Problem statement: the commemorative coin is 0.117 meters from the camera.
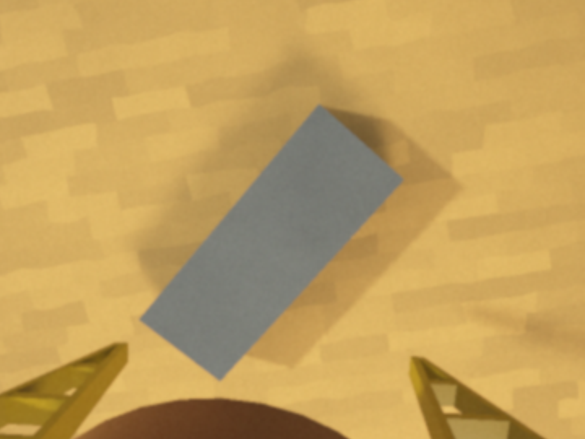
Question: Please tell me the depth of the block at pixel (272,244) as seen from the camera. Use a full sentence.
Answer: The block at pixel (272,244) has a depth from the camera of 0.201 meters.

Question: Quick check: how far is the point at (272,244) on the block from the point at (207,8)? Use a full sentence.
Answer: The segment joining the point at (272,244) on the block and the point at (207,8) has a length of 0.106 meters.

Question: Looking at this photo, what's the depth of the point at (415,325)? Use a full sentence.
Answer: The distance between the lens and the point at (415,325) is 0.235 meters.

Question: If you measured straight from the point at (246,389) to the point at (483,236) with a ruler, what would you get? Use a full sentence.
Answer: As the crow flies, the point at (246,389) to the point at (483,236) is 0.142 meters.

